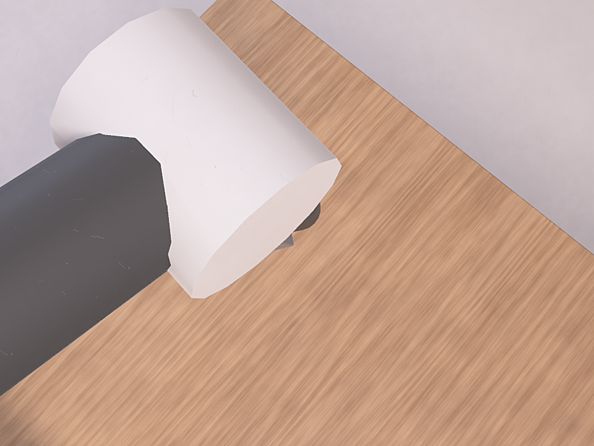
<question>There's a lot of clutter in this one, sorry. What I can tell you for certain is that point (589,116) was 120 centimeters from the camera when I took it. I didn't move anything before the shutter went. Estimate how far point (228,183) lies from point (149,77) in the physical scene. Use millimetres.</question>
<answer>49</answer>
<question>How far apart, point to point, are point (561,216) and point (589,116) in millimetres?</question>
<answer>173</answer>
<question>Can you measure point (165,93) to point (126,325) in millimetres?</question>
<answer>416</answer>
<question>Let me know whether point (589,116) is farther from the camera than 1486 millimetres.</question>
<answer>no</answer>
